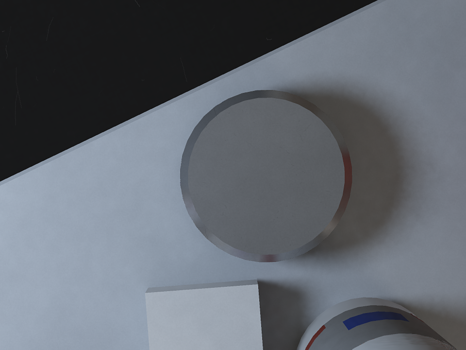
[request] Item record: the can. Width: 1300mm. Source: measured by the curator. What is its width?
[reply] About 84mm, going by the photo. Is 1300mm a typo?
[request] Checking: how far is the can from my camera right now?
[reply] Approximately 685mm
